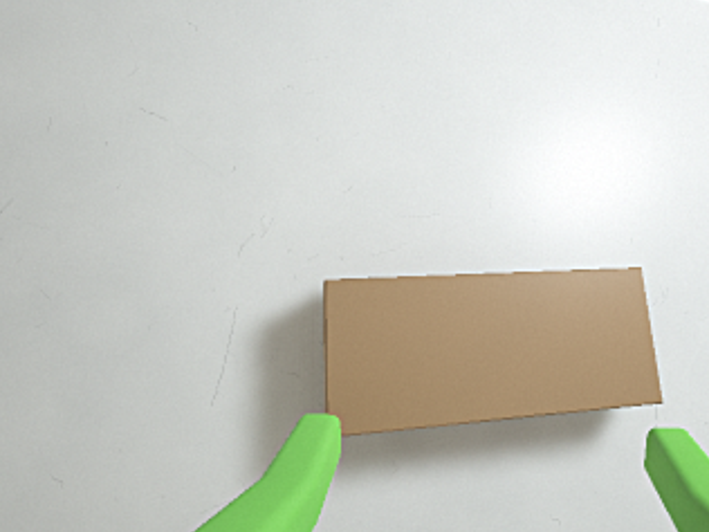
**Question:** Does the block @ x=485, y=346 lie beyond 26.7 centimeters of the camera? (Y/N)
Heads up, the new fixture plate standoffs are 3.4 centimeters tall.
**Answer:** N

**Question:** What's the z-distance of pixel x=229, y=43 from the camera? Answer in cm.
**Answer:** 28.1 centimeters

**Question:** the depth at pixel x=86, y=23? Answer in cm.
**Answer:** 27.8 centimeters

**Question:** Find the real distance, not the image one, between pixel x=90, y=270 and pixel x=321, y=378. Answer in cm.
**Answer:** 10.8 centimeters

